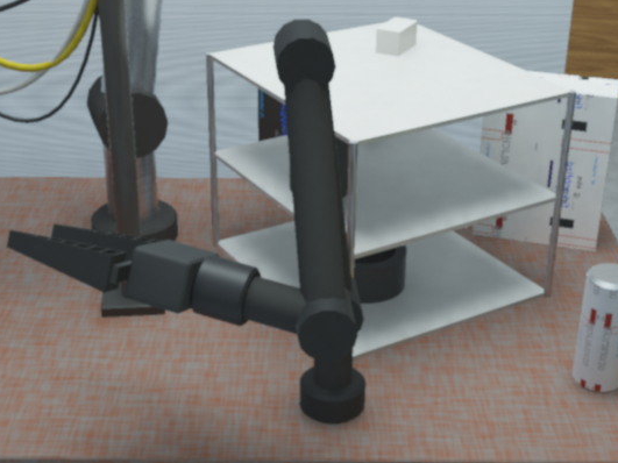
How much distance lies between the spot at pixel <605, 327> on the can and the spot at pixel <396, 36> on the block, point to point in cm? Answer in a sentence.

The 3D distance between the spot at pixel <605, 327> on the can and the spot at pixel <396, 36> on the block comes to 43.7cm.

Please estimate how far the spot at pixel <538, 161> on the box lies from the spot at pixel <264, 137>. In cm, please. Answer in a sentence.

A straight line from the spot at pixel <538, 161> on the box to the spot at pixel <264, 137> would be 39.7cm long.

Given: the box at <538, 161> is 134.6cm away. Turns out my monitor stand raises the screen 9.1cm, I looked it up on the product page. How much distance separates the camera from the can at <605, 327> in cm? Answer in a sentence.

Measured from the camera, the can at <605, 327> is 107.2cm away.

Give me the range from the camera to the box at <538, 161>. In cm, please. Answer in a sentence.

The range from the camera to the box at <538, 161> is 134.6cm.

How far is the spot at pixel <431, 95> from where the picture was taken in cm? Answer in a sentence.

Seen from the camera, the spot at pixel <431, 95> lies at a depth of 115.1cm.

